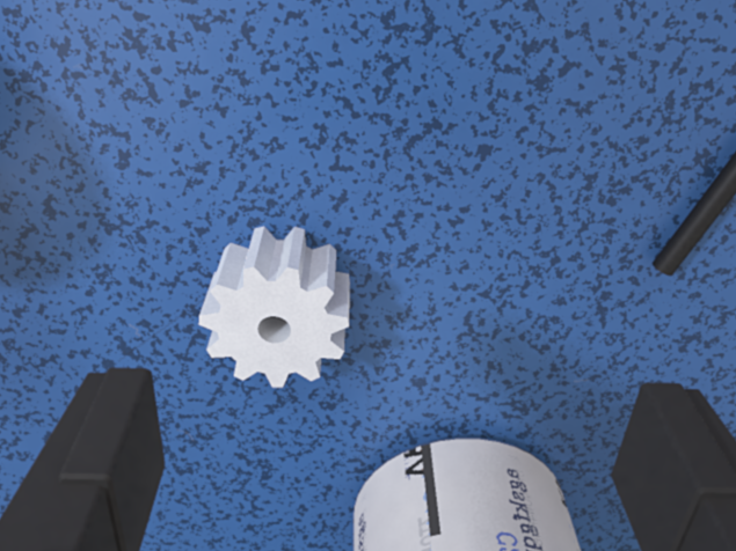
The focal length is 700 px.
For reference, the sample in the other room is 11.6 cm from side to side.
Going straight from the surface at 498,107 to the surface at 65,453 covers 13 cm.
